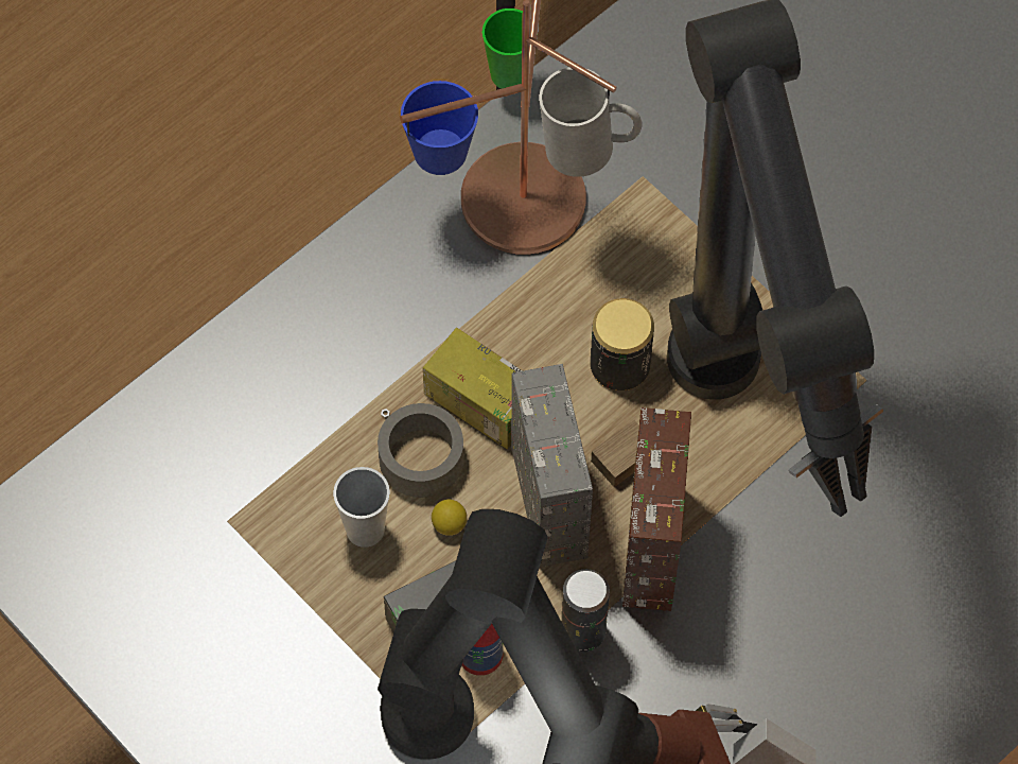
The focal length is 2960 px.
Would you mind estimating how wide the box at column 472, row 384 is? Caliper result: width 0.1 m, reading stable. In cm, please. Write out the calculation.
Actual span = 10.0 cm (your figure)
No estimate is needed, so the answer is 10.0 cm.
